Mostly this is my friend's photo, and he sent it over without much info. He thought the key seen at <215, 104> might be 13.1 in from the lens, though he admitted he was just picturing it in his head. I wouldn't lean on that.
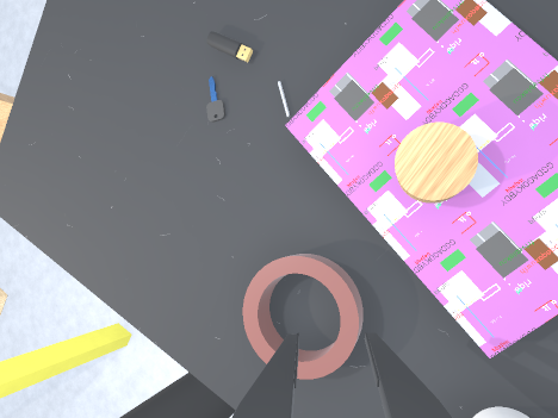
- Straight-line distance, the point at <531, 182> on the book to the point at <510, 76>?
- They're about 3 in apart.
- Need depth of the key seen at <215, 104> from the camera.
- The key seen at <215, 104> sits about 12.9 in away.
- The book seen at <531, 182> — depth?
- 7.5 in, roughly.
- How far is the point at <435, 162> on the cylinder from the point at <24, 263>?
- Around 92 in.
